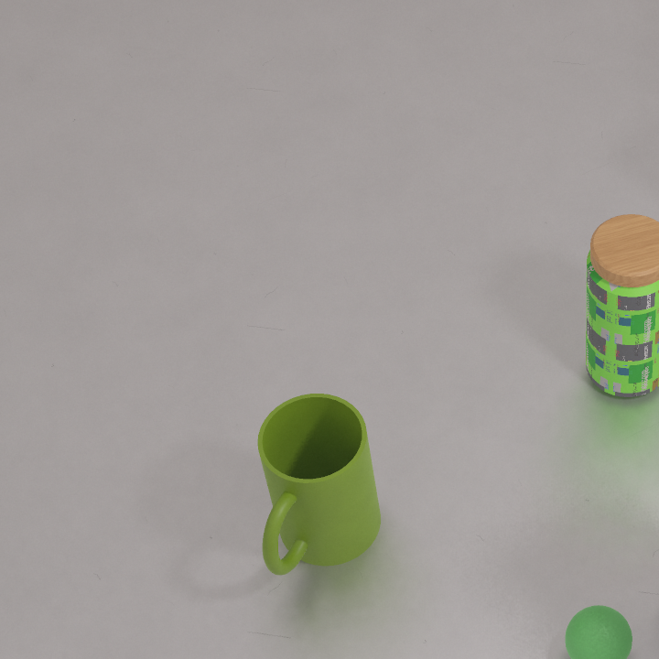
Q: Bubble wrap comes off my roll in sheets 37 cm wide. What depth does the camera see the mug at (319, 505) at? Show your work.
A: Actual size ≈ 11.9 cm
Edge pixels: (314, 393), (323, 565)
Size in pixels = √((323 - 314)² + (565 - 393)²) = 172 px
Focal length ≈ 1700 px
Distance = focal length · actual size / size in pixels = 1700 · 11.9 / 172 = 117.6 cm
